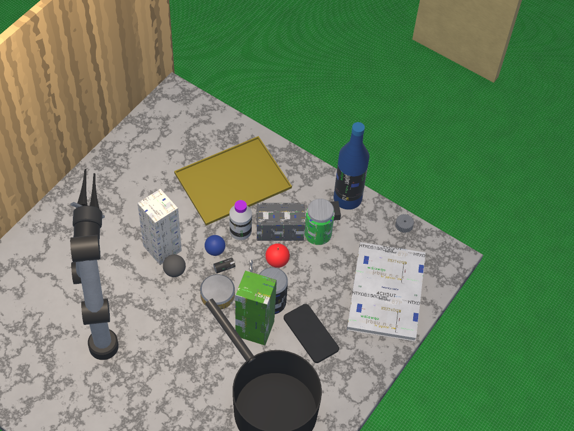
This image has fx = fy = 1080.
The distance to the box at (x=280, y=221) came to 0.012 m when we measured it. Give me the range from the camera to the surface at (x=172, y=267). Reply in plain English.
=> Close to 2.7 m.
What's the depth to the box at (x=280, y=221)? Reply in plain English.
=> About 2.7 m, going by the photo. Is 0.012 m a typo?
